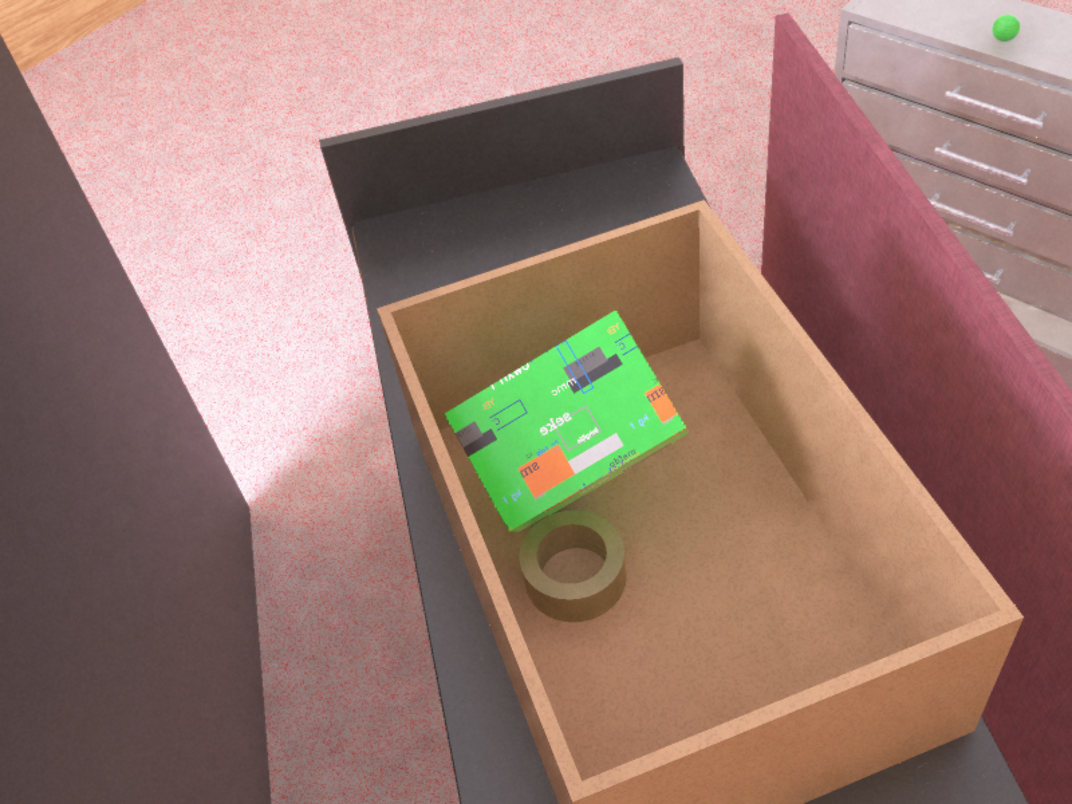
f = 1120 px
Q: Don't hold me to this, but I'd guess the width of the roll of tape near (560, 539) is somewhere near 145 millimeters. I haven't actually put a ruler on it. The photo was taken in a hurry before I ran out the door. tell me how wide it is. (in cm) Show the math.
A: Depth: about 120.1 cm
Edges: (520, 566), (625, 566)
Apparent size = 625 - 520 = 105 px
Actual size = depth * apparent size / focal length = 120.1 * 105 / 1120 = 11.3 cm
